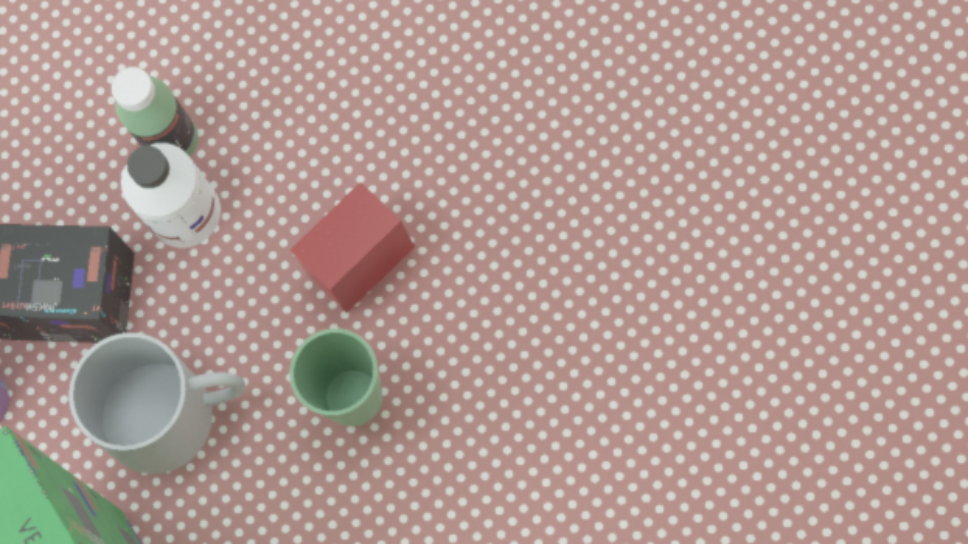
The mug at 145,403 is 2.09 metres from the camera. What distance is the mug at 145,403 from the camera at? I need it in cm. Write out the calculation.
Distance ~ 209.0 cm (given)
So the depth is 209.0 cm.
